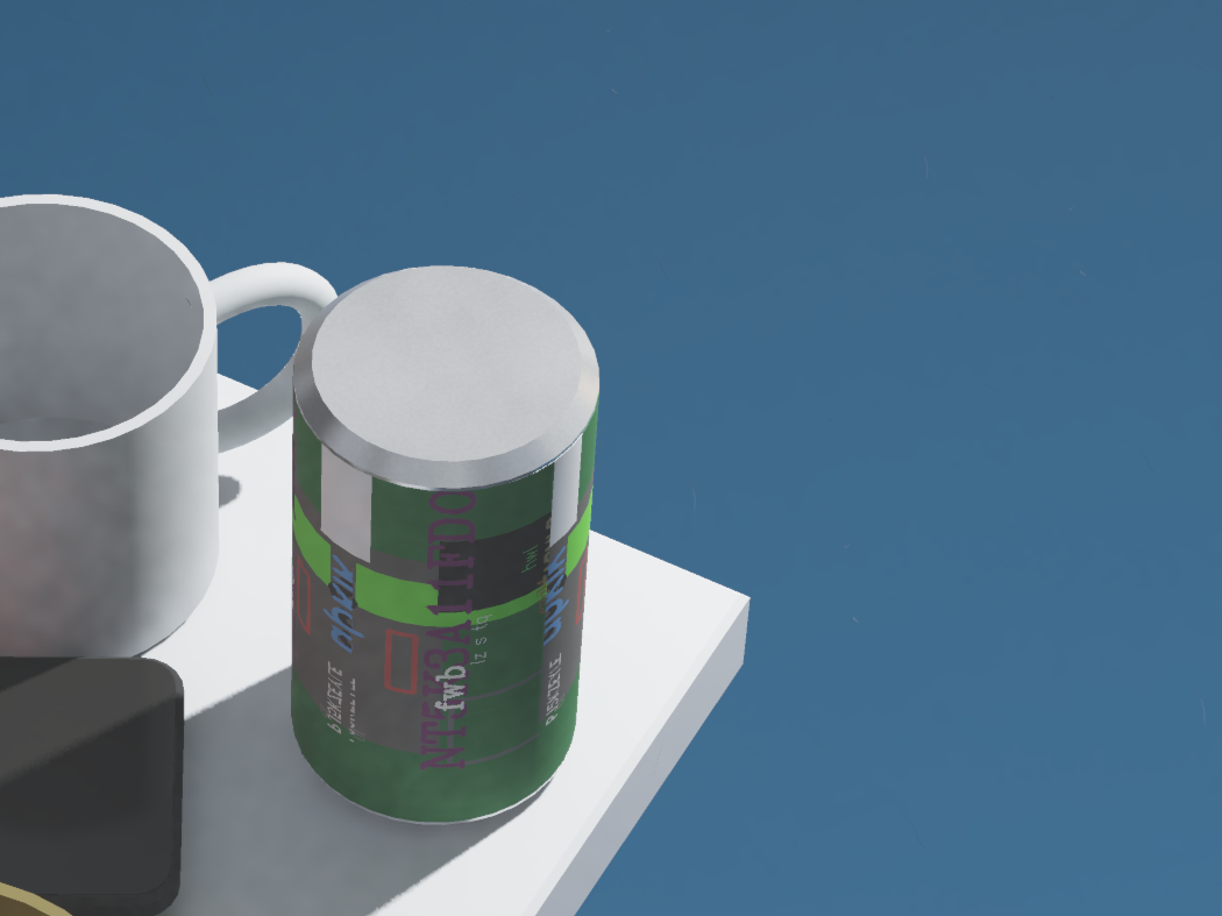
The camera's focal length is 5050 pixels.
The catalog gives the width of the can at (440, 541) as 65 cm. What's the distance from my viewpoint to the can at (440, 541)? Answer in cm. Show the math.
65 cm can't be right, so I'll go by the picture.
Actual size ≈ 6.5 cm
Endpoints: (293, 544), (588, 546)
Apparent size = √((588 − 293)² + (546 − 544)²) = 295 px
Depth = focal length × actual size / apparent size = 5050 × 6.5 / 295 = 111.3 cm
